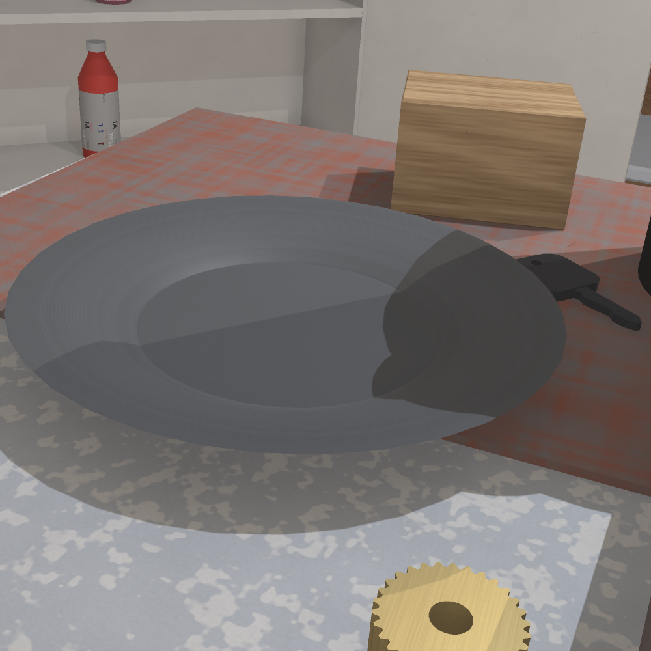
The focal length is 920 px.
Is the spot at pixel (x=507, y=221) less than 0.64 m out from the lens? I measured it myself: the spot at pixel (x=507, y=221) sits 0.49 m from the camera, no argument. Yes.
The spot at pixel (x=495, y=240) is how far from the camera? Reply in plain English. The depth is 0.47 m.
